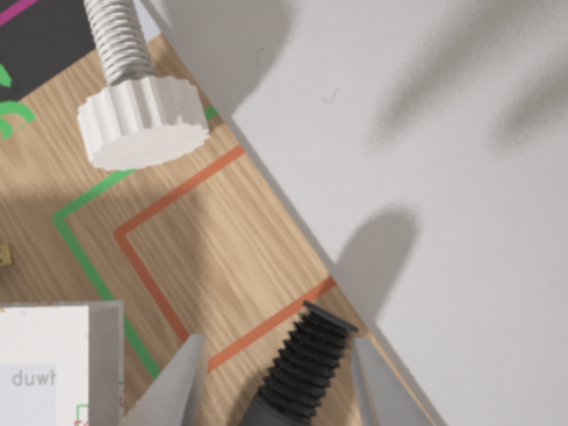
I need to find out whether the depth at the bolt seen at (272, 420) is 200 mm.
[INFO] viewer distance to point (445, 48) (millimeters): 184
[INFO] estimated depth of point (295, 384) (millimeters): 145
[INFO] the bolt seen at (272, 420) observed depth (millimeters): 143
